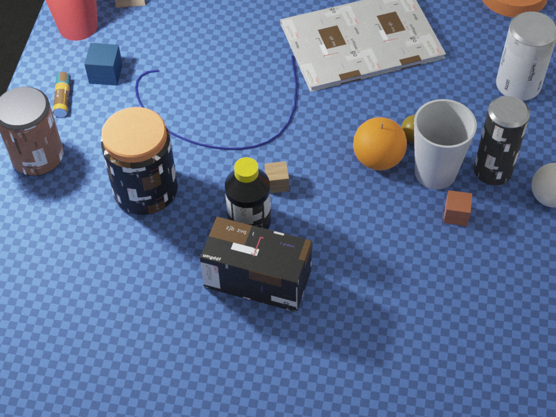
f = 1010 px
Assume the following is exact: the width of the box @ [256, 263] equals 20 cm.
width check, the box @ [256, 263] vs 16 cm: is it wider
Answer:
yes
